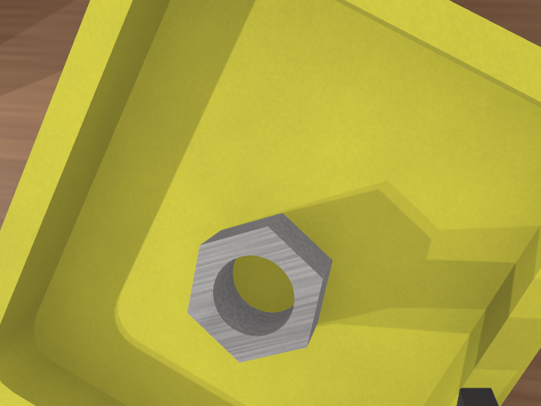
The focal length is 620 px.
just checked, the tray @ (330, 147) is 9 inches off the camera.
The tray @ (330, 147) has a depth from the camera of 9 inches.
